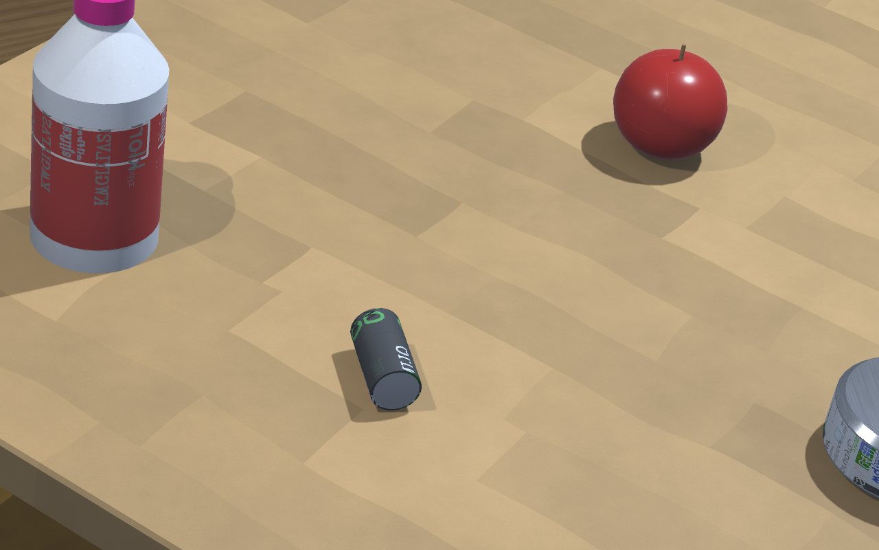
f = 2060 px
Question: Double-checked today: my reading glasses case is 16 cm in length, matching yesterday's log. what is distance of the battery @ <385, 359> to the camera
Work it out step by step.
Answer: Physical size ≈ 5.5 cm
Edges: (369, 309), (402, 408)
Size in the image = √((402 - 369)² + (408 - 309)²) = 104 px
Depth = focal length × physical size / size in the image = 2060 × 5.5 / 104 = 108.9 cm
